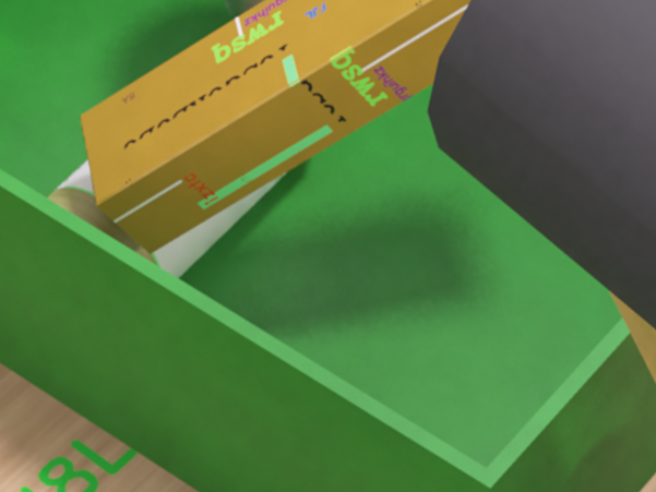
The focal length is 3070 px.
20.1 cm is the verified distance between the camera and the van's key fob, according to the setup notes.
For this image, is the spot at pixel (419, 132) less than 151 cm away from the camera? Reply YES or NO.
YES

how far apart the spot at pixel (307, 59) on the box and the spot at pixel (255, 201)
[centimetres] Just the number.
13.1

